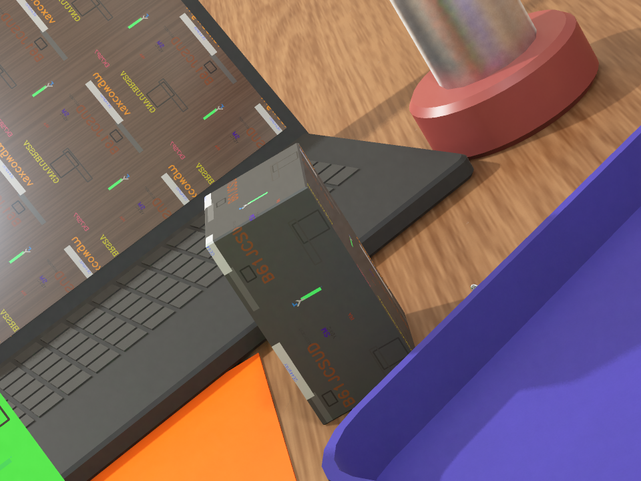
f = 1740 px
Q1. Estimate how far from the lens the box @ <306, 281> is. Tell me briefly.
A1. I'd estimate 0.736 meters.

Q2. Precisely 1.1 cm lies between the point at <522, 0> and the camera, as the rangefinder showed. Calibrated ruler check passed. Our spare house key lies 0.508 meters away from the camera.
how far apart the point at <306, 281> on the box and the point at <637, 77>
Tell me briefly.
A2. Roughly 0.265 meters in a straight line.

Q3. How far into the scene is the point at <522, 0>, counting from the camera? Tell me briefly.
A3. It looks closer to 1.136 meters, so I'd double-check that 1.1 cm.

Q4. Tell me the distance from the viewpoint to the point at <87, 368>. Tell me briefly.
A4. 0.944 meters from the camera.

